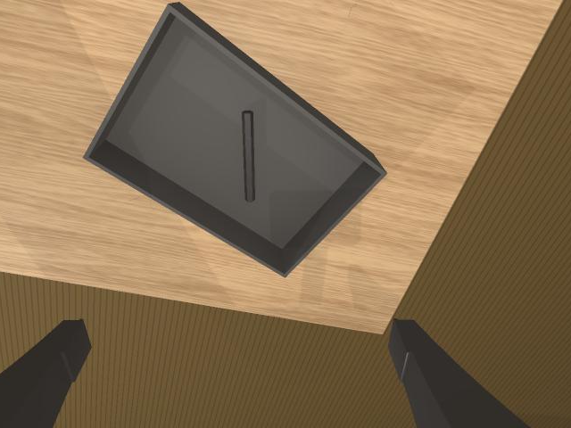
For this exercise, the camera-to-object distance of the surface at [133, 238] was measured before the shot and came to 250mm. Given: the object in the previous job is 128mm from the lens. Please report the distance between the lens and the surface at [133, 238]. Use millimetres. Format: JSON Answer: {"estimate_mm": 250}
